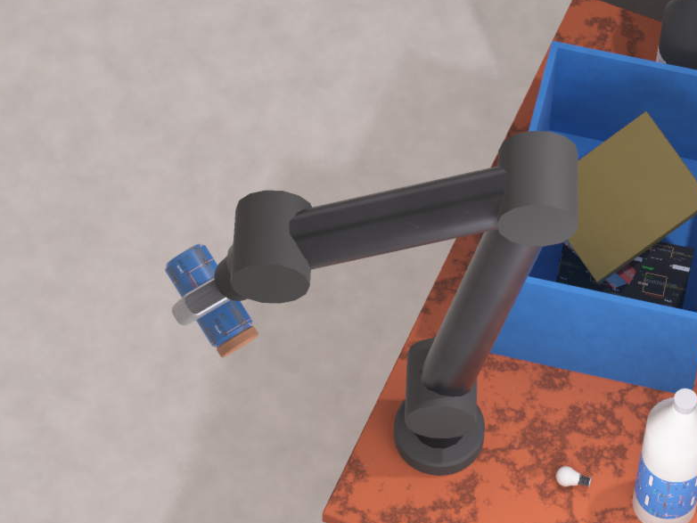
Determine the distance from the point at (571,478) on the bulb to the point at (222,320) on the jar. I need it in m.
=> 0.59 meters
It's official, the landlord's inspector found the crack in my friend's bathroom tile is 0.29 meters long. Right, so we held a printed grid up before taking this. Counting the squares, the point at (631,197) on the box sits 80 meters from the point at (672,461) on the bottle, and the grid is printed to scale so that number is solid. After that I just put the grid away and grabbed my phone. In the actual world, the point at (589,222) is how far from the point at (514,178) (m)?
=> 0.62 meters
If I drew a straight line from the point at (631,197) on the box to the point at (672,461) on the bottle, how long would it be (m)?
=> It looks closer to 0.42 meters, so I'd double-check that 80 meters.
